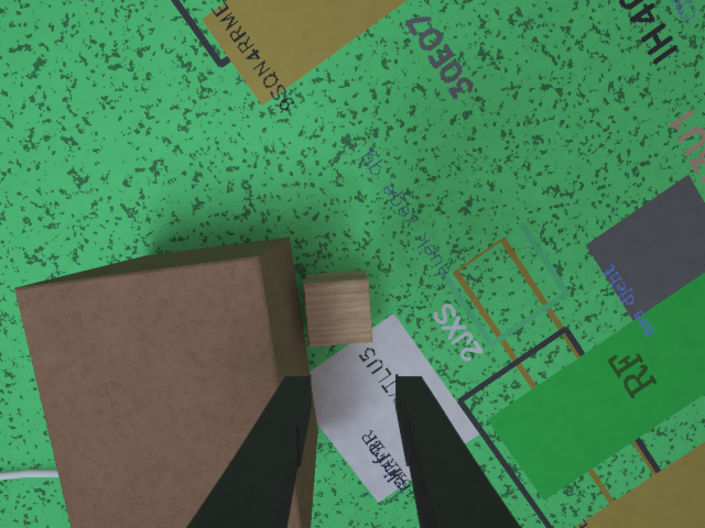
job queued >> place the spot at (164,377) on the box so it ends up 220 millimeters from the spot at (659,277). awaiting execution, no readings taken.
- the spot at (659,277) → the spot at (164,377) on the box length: 263 millimeters
